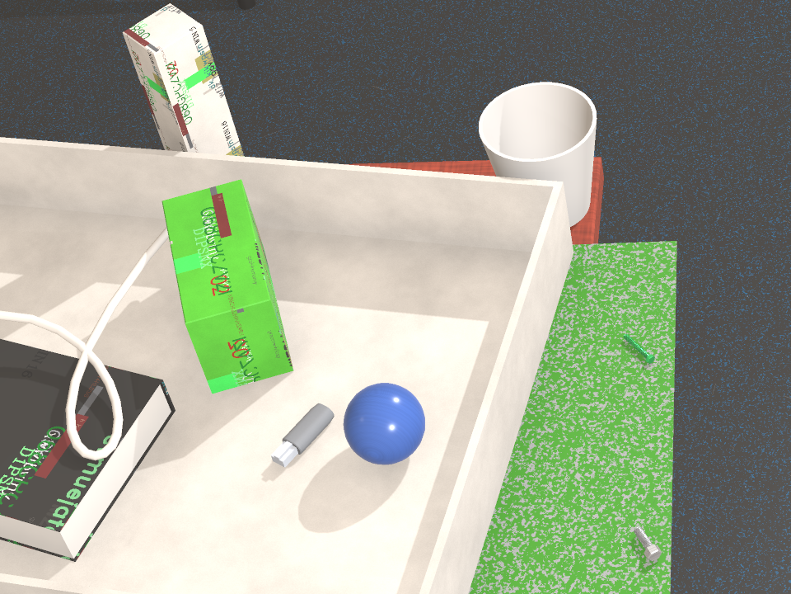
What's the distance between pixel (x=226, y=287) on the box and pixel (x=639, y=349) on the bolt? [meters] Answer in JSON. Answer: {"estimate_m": 0.3}
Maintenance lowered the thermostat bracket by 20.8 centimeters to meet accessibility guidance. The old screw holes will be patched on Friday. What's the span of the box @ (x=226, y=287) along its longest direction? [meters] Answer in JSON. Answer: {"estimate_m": 0.15}
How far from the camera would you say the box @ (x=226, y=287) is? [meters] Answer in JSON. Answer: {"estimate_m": 1.3}
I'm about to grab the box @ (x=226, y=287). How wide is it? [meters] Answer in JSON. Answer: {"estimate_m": 0.07}
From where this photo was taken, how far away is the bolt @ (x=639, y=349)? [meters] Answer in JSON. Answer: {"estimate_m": 1.31}
